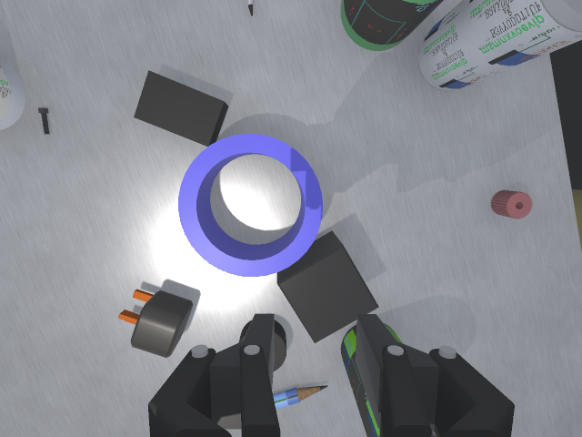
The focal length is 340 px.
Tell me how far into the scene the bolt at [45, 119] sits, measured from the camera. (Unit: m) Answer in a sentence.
The range from the camera to the bolt at [45, 119] is 0.267 meters.

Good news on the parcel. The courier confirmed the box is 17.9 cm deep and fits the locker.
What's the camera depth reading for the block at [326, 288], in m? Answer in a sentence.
In camera coordinates, the block at [326, 288] has a depth of 0.244 meters.

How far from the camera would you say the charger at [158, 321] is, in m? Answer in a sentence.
Measured from the camera, the charger at [158, 321] is 0.255 meters away.

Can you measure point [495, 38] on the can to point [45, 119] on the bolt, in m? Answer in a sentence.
The direct distance between point [495, 38] on the can and point [45, 119] on the bolt works out to 0.313 meters.

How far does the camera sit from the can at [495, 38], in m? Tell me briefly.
The can at [495, 38] sits 0.183 meters from the camera.

